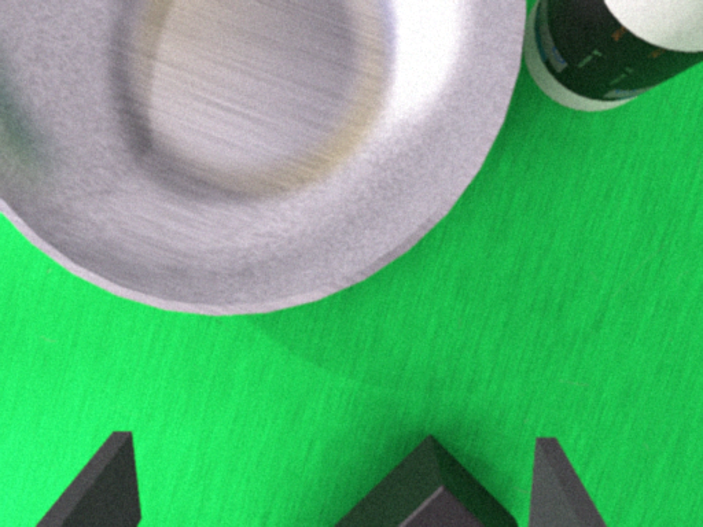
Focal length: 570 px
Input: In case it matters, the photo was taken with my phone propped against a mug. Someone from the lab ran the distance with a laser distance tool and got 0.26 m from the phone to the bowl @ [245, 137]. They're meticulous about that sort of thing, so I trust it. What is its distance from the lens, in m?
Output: 0.26 m.
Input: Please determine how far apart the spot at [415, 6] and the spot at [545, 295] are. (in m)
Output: 0.141 m.
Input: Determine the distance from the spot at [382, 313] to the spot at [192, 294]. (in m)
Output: 0.088 m.
